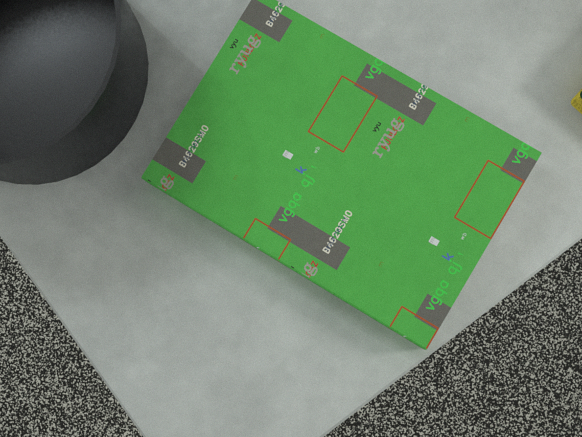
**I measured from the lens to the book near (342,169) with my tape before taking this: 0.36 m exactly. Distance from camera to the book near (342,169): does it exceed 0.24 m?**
Yep

